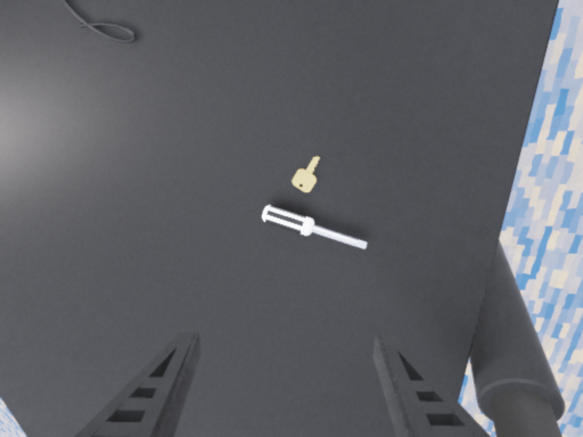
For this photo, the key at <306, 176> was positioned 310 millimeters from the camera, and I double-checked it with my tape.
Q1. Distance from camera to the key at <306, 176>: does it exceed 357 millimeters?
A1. No

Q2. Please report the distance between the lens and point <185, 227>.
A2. The depth is 380 millimeters.

